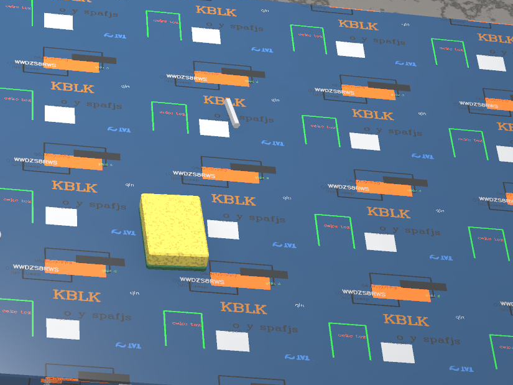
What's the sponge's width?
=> 0.07 m
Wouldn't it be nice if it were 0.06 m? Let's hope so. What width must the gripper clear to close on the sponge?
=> 0.07 m
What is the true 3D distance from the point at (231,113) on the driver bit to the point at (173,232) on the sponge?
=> 0.26 m
